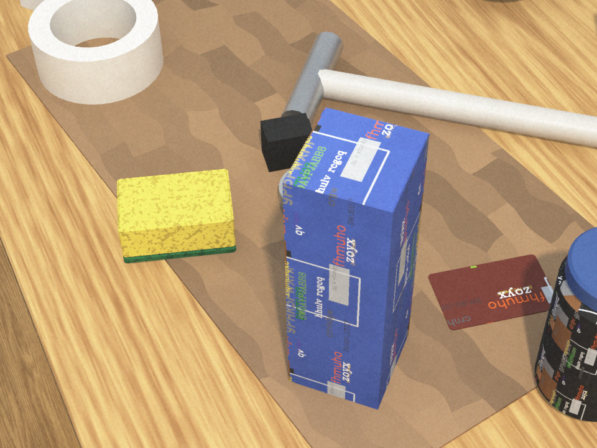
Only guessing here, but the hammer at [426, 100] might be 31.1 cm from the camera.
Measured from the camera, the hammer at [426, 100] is 92.7 cm away.
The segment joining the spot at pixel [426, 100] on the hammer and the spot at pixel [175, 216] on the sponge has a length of 24.9 cm.
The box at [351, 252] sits 63.8 cm from the camera.
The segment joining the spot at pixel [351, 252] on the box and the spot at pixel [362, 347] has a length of 8.8 cm.
